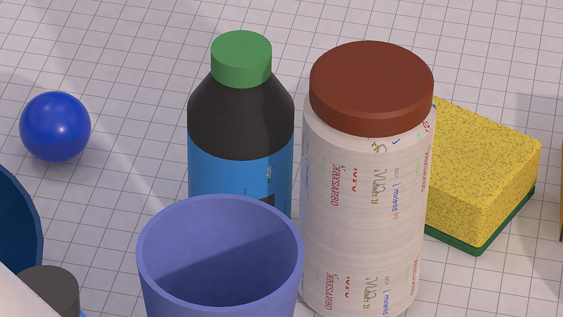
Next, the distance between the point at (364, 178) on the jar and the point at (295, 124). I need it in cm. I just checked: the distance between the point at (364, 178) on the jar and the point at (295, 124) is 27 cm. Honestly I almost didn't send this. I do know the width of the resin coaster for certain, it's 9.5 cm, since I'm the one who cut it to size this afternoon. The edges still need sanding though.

27

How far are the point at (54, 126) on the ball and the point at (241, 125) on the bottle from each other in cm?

18.8

